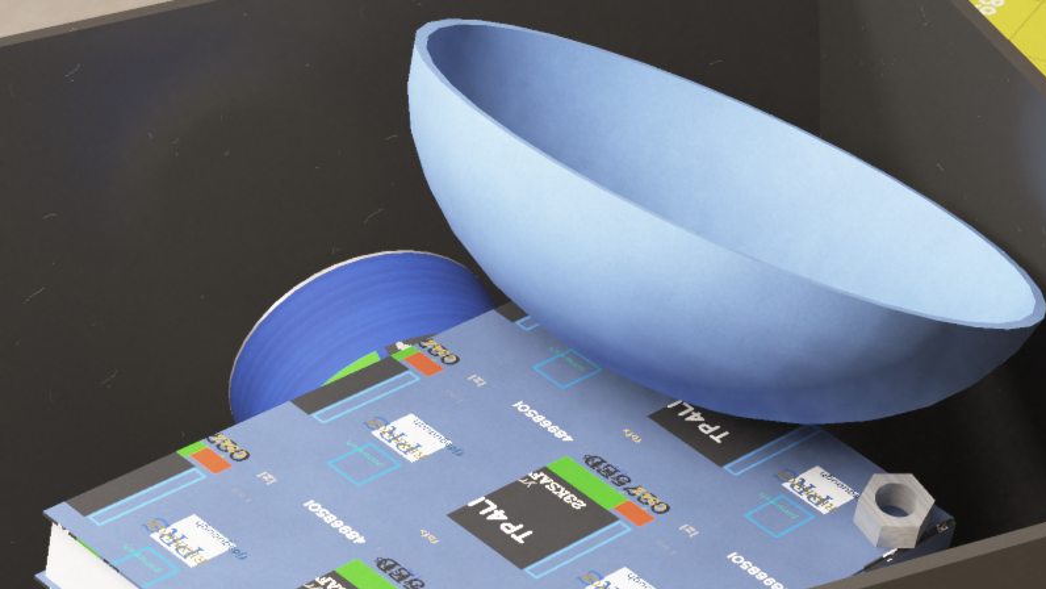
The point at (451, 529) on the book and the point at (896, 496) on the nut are 11 centimeters apart.
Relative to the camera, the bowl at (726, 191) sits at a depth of 110.2 centimeters.
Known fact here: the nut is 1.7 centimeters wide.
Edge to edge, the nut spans 1.7 centimeters.
